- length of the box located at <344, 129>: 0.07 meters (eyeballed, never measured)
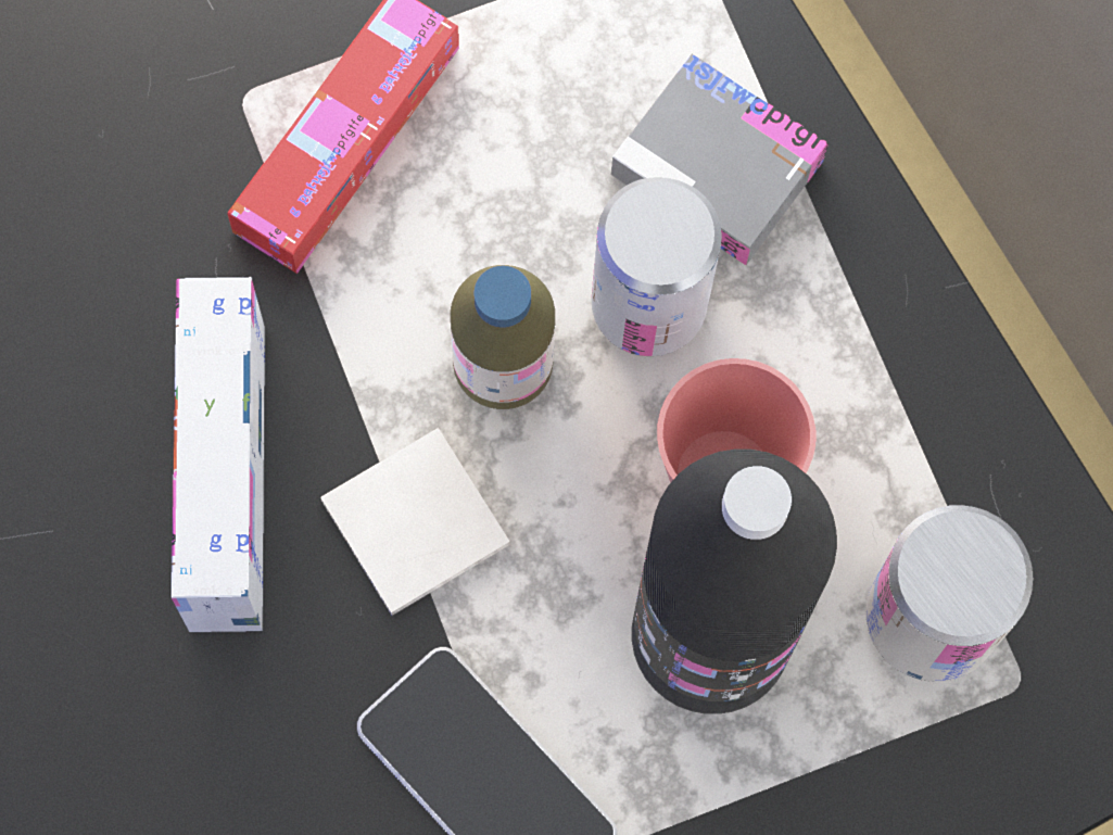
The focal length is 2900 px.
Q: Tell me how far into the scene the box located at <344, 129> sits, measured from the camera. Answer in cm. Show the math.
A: Actual size ~ 17.1 cm
Edges: (258, 248), (430, 9)
Size in the image = sqrt((430 - 258)**2 + (248 - 9)**2) = 294 px
Depth = focal length * actual size / size in the image = 2900 * 17.1 / 294 = 168.7 cm
